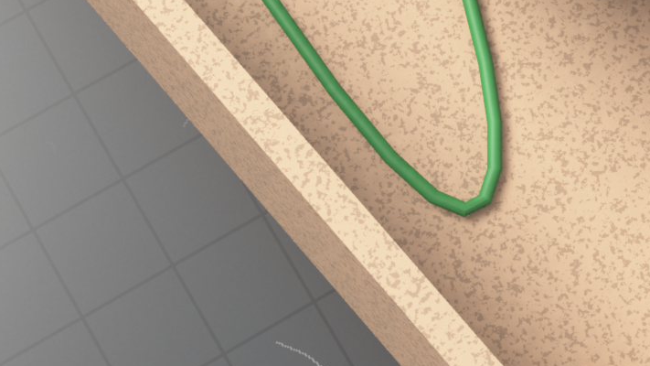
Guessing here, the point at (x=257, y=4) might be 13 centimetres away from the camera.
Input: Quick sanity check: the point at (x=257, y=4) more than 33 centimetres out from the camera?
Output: Yes.
